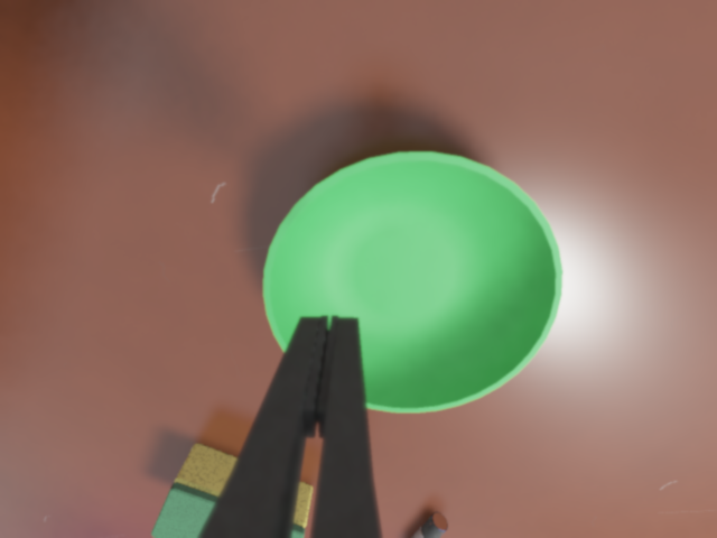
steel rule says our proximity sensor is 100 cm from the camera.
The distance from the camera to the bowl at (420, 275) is 19.5 cm.
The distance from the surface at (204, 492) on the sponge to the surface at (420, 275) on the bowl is 20.9 cm.
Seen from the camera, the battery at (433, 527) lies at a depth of 27.9 cm.
